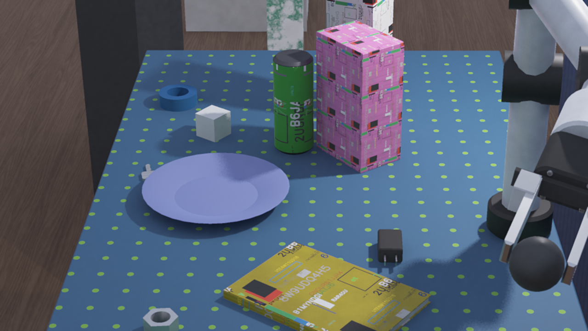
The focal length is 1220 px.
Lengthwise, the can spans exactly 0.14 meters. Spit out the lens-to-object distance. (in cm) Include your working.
Real span = 14.0 cm (as stated)
Endpoints: (292, 49), (294, 154)
Apparent span = √((294 − 292)² + (154 − 49)²) = 105 px
Distance = focal length × real span / apparent span = 1220 × 14.0 / 105 = 162.7 cm
